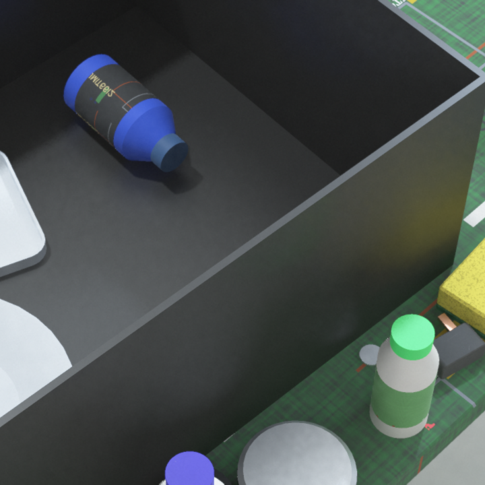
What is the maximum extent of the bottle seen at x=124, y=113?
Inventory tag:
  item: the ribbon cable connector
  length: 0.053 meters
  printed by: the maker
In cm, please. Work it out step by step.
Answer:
Distance from the camera ≈ 129.2 cm
Edge pixels: (75, 69), (180, 162)
Span in pixels = √((180 − 75)² + (162 − 69)²) = 140 px
Focal length ≈ 1550 px
Physical span = distance from the camera × span in pixels ÷ focal length = 129.2 × 140 ÷ 1550 = 11.7 cm
